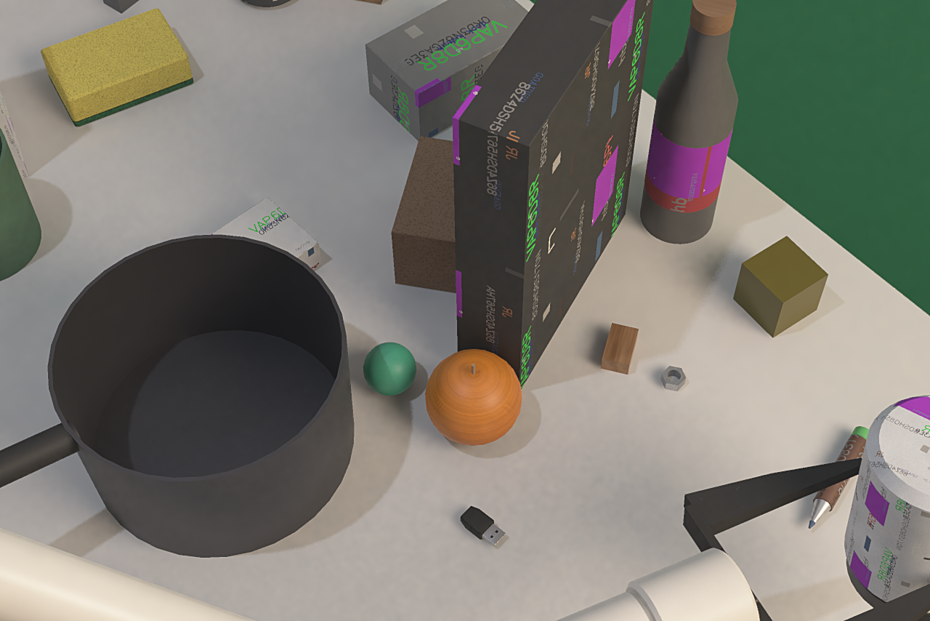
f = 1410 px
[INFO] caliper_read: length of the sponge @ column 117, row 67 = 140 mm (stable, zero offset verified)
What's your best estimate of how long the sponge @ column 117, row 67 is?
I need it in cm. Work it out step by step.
Physical size = 14.0 cm, as given
So the length is 14.0 cm.
